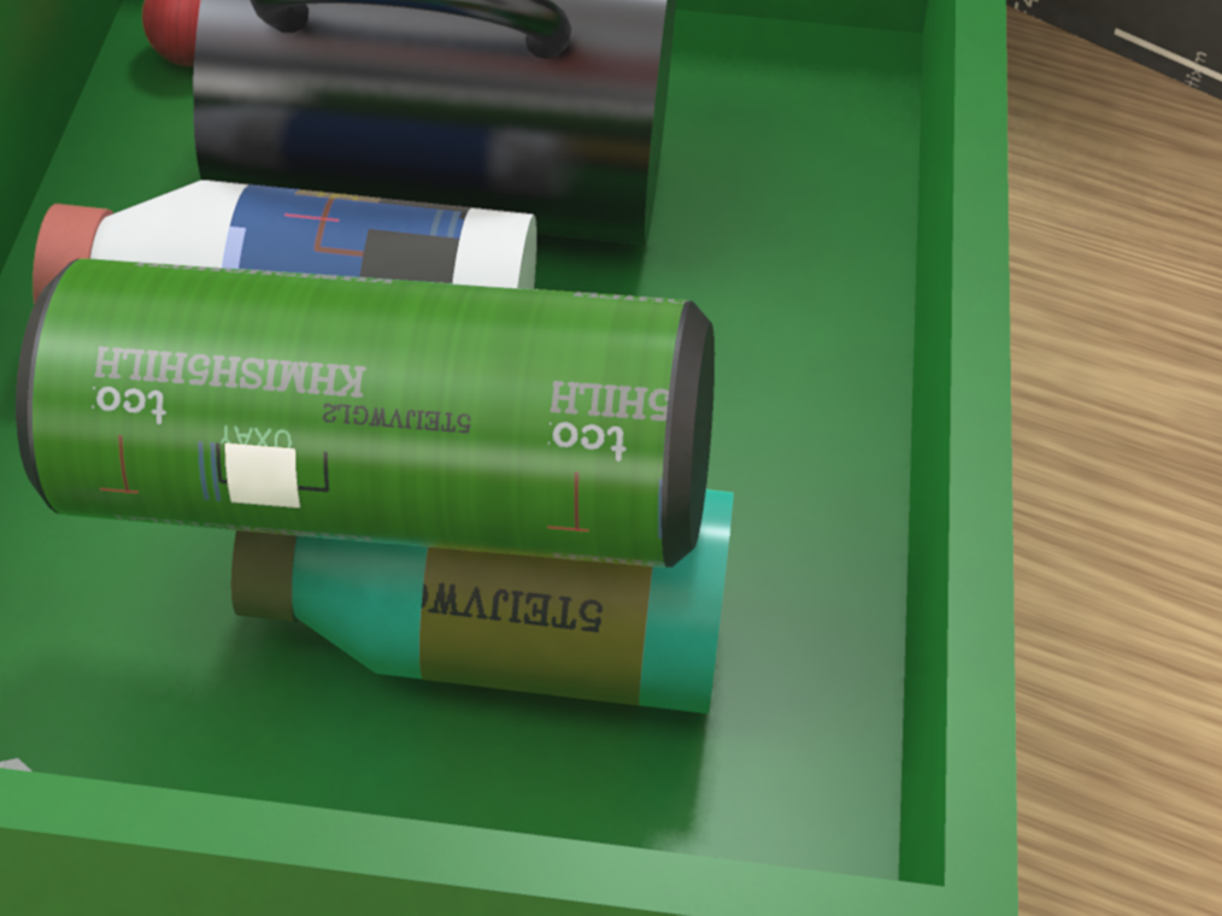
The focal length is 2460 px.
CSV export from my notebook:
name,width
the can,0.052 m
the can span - 0.136 m
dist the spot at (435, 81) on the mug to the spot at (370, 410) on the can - 0.153 m
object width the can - 0.052 m
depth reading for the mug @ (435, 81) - 0.602 m
